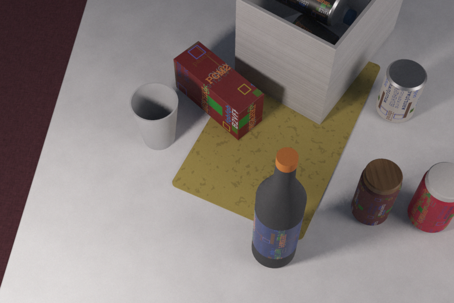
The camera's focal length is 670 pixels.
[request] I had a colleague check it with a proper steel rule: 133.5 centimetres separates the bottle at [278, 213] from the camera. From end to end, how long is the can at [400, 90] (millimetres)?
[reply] 171
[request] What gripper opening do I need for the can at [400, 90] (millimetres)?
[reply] 100
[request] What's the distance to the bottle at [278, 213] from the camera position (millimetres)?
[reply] 1335
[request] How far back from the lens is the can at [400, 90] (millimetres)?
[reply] 1663
